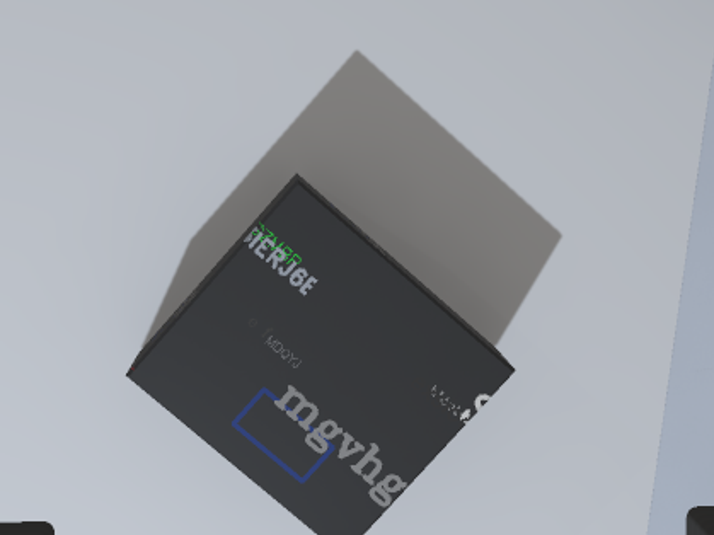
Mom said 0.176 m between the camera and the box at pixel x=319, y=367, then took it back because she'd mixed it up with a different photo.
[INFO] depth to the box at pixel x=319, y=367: 0.238 m
